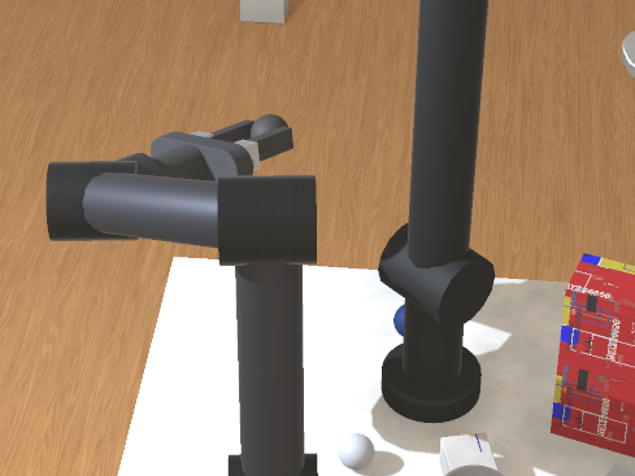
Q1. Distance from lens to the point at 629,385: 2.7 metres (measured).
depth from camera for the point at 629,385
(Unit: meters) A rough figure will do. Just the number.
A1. 2.7

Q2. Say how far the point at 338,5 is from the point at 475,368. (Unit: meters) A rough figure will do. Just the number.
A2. 2.8

